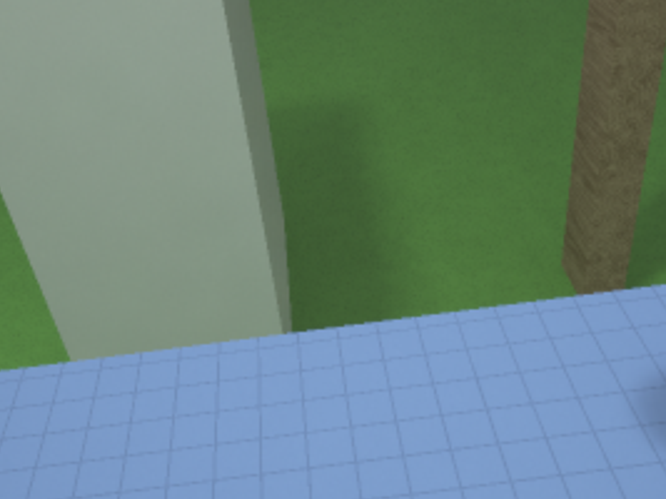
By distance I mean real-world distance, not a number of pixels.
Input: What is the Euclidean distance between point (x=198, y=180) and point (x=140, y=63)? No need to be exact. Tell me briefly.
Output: Close to 7in.
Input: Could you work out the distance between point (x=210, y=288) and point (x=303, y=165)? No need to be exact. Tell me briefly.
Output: I'd say 40in.
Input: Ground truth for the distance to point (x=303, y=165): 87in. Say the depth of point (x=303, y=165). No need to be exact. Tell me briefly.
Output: 87in from the camera.
